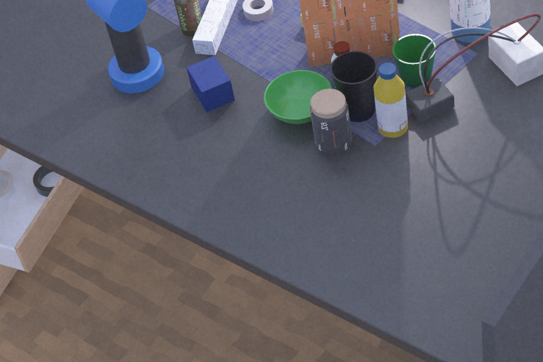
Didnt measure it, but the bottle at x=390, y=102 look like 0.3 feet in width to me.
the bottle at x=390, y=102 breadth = 0.2 feet.
